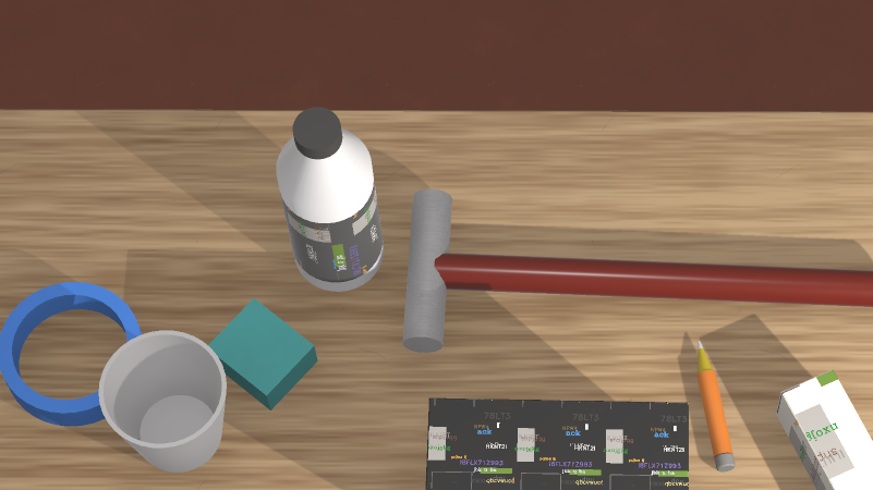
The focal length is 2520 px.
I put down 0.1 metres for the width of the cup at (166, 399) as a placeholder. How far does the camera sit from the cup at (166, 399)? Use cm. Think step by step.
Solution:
Real size ~ 8.8 cm
Edge pixels: (118, 348), (219, 442)
Size in pixels = sqrt((219 - 118)**2 + (442 - 348)**2) = 138 px
Distance from the camera = focal length * real size / size in pixels = 2520 * 8.8 / 138 = 160.7 cm
